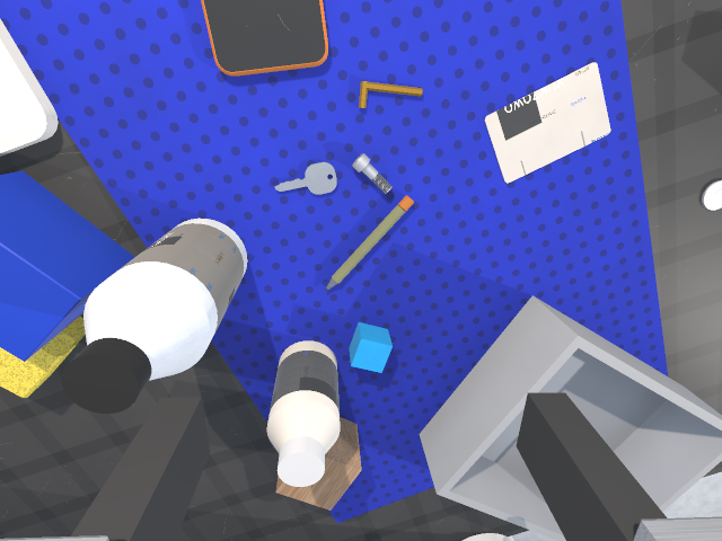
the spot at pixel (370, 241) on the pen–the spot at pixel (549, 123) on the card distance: 159 mm
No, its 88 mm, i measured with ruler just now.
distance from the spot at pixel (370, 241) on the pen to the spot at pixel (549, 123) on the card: 88 mm
